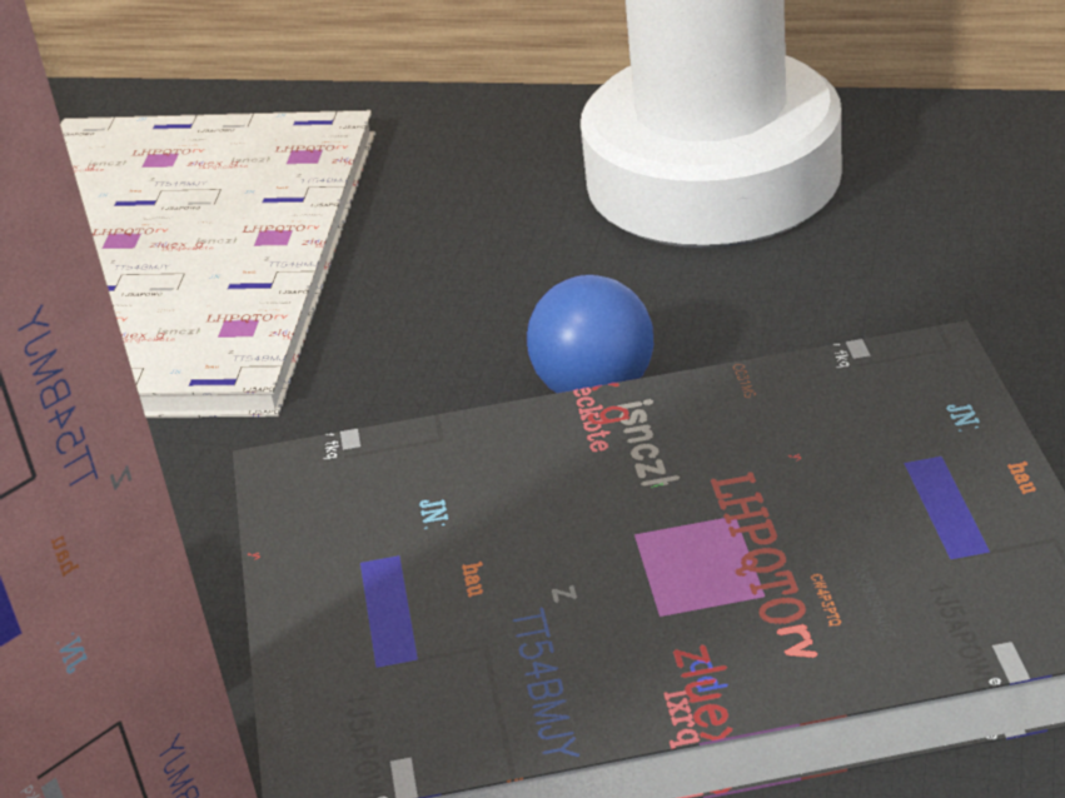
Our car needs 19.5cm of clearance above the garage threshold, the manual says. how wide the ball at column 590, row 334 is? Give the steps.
Depth ≈ 68.9 cm
Opposite edges: (527, 342), (649, 320)
Size in pixels = √((649 - 527)² + (342 - 320)²) = 124 px
Focal length ≈ 2070 px
Real size = depth × size in pixels / focal length = 68.9 × 124 / 2070 = 4.1 cm
